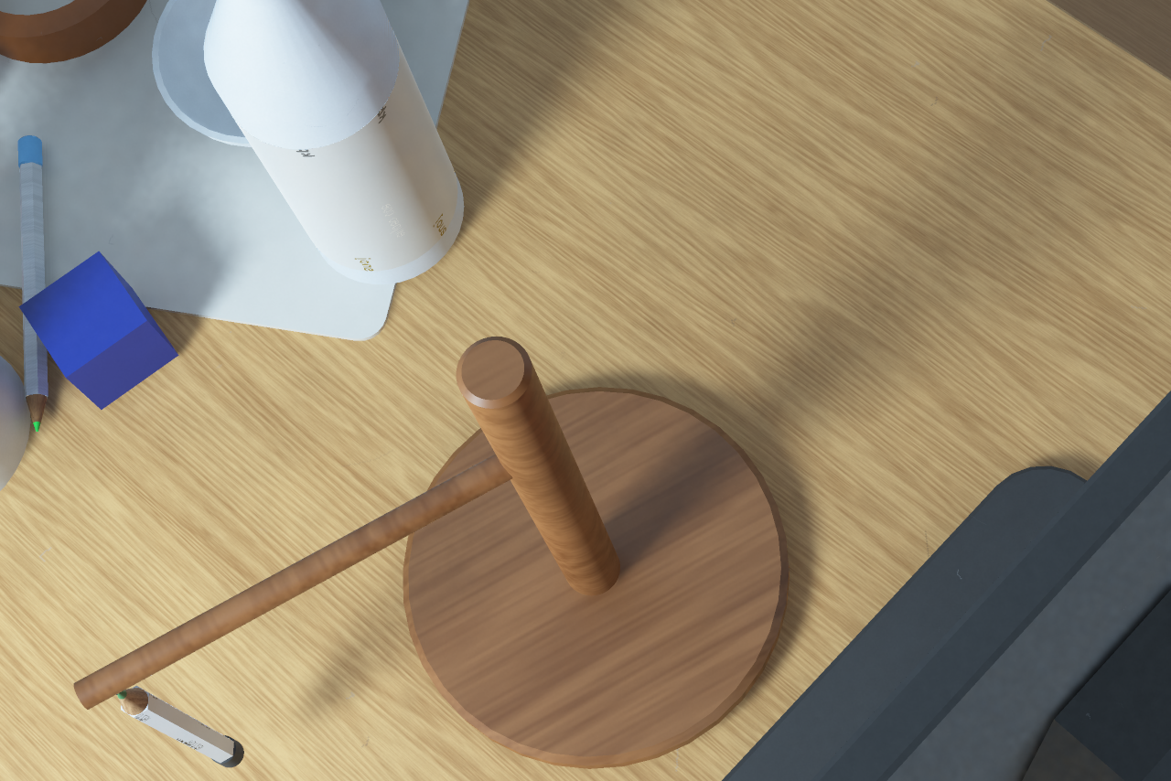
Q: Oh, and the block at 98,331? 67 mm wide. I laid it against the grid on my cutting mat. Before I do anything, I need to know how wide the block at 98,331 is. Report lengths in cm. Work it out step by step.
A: Real span = 6.7 cm (from the question)
Answer: 6.7 cm
